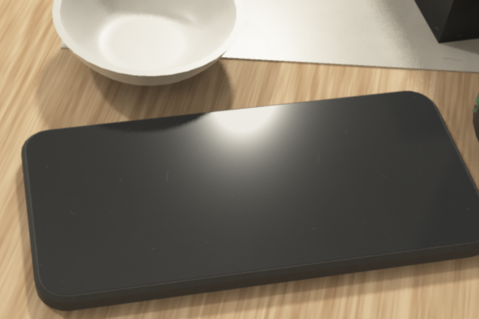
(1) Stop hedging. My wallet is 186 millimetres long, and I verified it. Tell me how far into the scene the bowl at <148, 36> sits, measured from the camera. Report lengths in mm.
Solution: 366 millimetres
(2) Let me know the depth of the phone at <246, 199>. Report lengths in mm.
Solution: 311 millimetres
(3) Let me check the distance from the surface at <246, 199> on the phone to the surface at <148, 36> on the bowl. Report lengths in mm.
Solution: 95 millimetres
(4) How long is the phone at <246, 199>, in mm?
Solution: 159 millimetres
